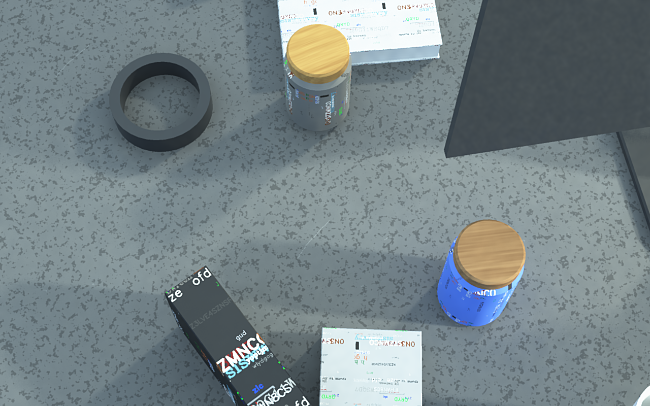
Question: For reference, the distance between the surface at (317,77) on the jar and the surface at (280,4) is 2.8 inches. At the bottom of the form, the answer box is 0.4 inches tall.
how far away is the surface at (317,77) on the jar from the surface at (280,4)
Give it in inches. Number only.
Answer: 2.8

